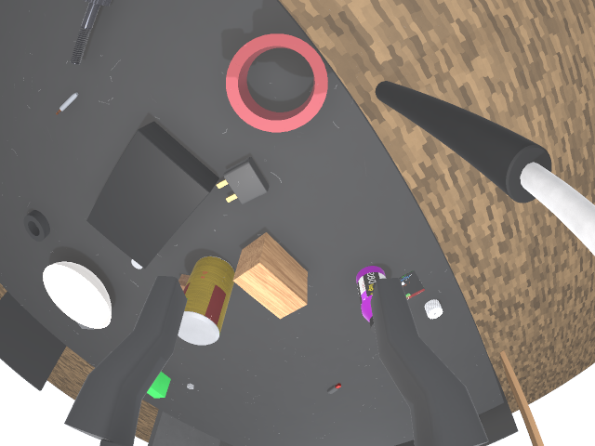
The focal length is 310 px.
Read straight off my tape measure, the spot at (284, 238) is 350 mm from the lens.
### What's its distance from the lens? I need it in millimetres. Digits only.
350

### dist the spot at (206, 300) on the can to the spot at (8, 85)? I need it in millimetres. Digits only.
390

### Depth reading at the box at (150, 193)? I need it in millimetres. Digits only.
284

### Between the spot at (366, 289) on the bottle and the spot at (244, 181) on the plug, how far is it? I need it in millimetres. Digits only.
180

